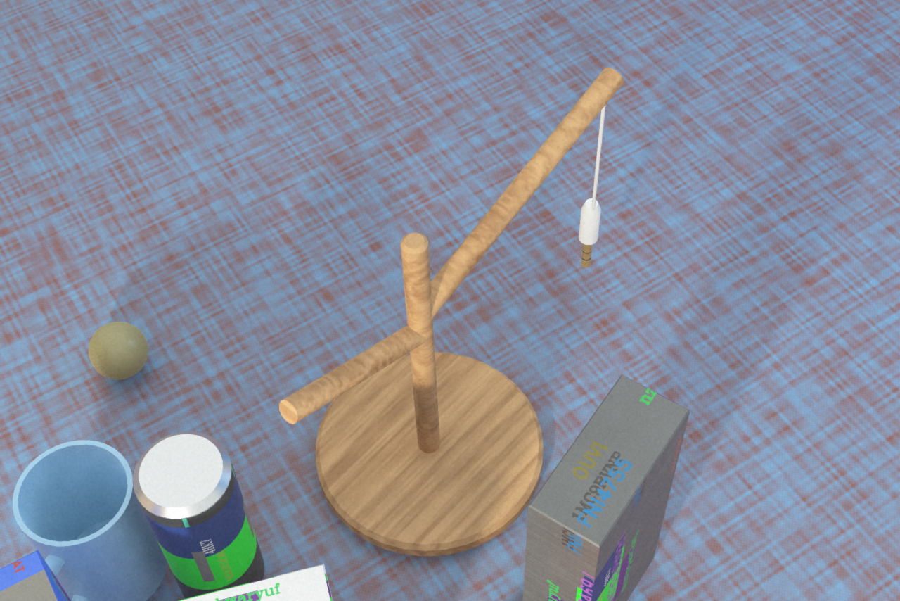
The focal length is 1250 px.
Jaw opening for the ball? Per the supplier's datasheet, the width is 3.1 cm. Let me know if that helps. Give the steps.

Physical size = 3.1 cm (given)
Answer: 3.1 cm
